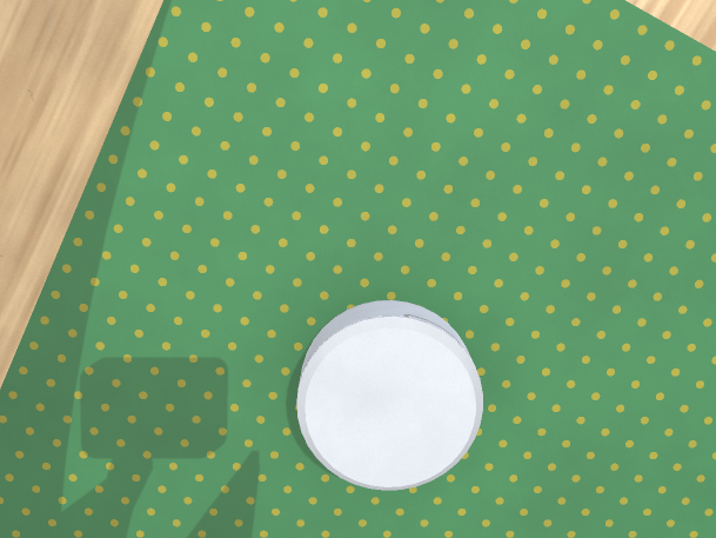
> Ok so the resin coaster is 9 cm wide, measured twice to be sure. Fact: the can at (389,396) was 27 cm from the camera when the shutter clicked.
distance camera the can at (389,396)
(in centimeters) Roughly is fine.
27
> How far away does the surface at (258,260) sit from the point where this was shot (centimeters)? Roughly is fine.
29
